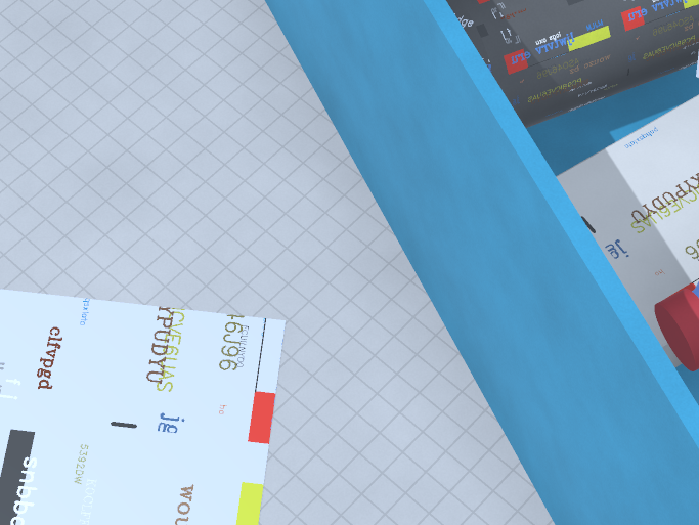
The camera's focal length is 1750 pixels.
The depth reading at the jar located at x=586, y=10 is 0.758 metres.
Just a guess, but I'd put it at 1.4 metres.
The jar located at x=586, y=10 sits 0.758 metres from the camera.
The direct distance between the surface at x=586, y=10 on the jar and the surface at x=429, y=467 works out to 0.207 metres.
